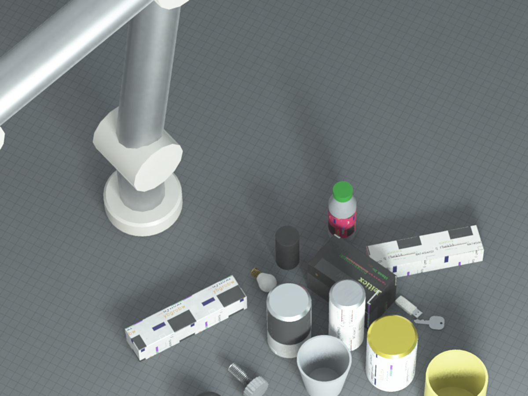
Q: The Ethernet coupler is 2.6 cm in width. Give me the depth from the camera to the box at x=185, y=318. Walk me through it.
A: Actual span ≈ 5.4 cm
Edges: (178, 302), (194, 334)
Span in pixels = √((194 - 178)² + (334 - 302)²) = 36 px
Focal length ≈ 2420 px
Distance = focal length × actual span / span in pixels = 2420 × 5.4 / 36 = 363.0 cm
